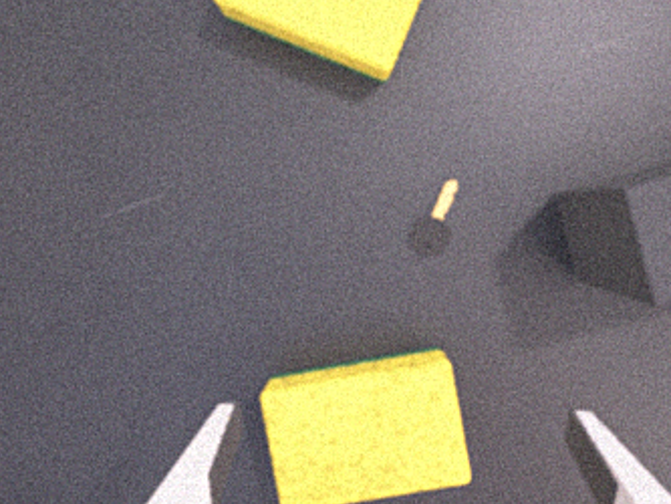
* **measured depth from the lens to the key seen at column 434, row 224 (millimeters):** 265
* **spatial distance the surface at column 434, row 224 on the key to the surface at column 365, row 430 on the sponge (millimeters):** 110
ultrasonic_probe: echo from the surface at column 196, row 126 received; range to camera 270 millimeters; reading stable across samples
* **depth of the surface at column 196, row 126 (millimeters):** 270
